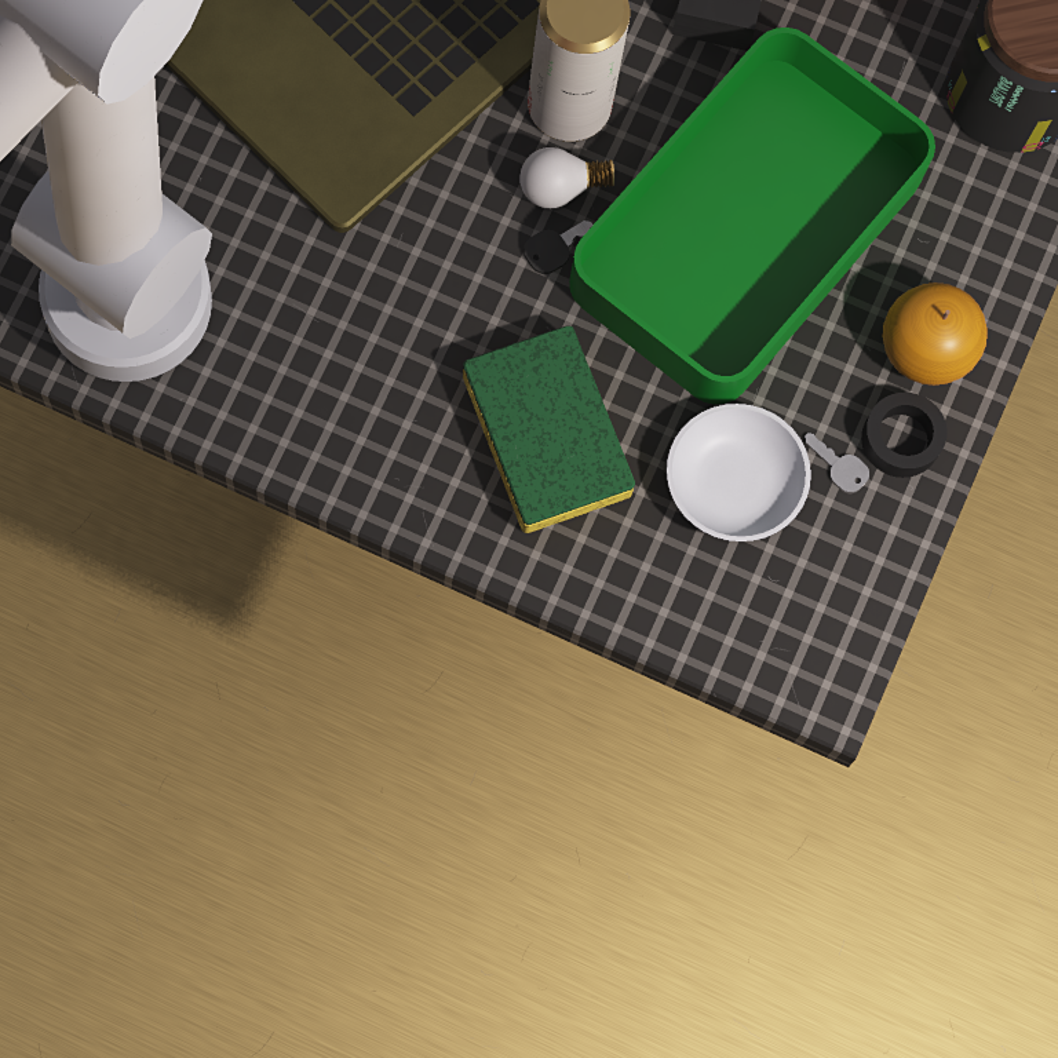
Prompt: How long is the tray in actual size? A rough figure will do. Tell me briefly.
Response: That's around 0.2 metres.

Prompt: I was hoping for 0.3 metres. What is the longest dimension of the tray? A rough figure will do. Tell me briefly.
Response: About 0.2 metres.

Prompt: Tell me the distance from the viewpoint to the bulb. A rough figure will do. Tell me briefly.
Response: That's 1.6 metres.

